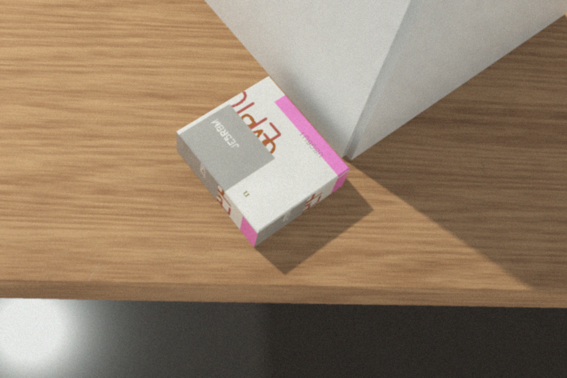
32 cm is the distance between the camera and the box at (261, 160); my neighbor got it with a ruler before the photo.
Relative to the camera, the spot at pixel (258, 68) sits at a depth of 36.2 cm.
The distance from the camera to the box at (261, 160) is 32 cm.
